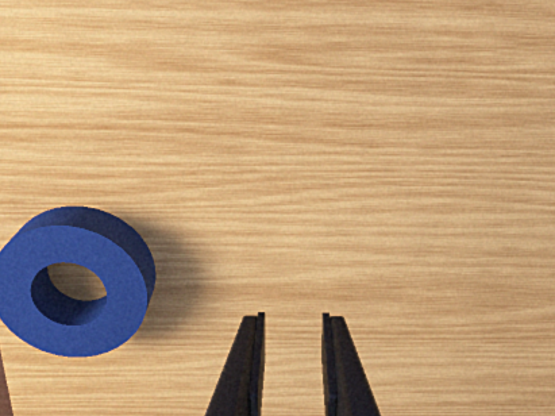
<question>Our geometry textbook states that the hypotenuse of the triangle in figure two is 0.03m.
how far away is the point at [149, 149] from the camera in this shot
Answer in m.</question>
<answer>0.23</answer>
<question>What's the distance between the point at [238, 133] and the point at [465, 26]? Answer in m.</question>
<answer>0.1</answer>
